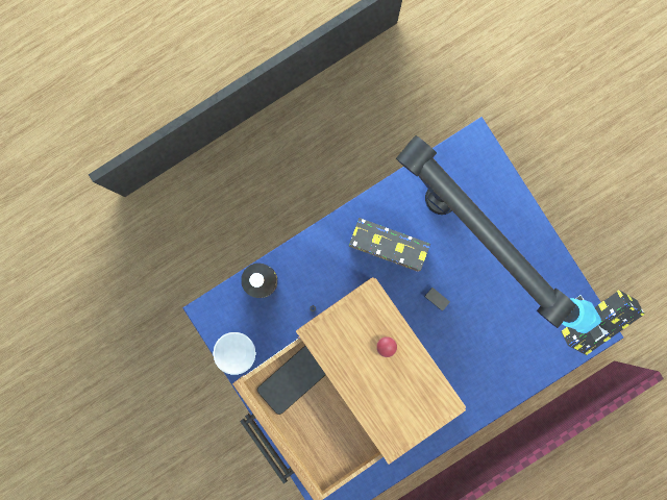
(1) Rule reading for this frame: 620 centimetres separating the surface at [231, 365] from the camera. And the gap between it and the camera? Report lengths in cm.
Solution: 620 centimetres
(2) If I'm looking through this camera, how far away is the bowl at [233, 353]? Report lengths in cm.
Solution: roughly 620 centimetres
